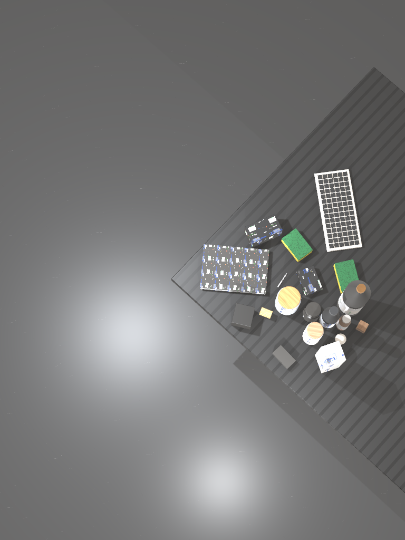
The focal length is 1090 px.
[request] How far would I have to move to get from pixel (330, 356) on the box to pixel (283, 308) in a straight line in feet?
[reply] 0.9
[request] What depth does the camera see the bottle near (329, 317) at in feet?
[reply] 12.5
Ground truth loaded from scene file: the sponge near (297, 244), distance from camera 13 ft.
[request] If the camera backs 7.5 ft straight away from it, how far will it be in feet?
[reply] 20.5
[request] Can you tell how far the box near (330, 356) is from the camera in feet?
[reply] 12.1
